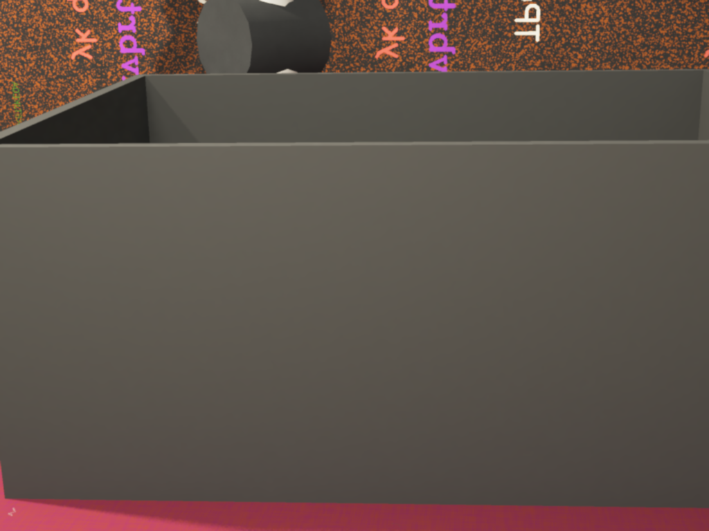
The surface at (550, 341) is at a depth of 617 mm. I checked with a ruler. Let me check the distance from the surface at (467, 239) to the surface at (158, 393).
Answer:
209 mm
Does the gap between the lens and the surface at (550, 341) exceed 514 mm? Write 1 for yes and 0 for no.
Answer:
1
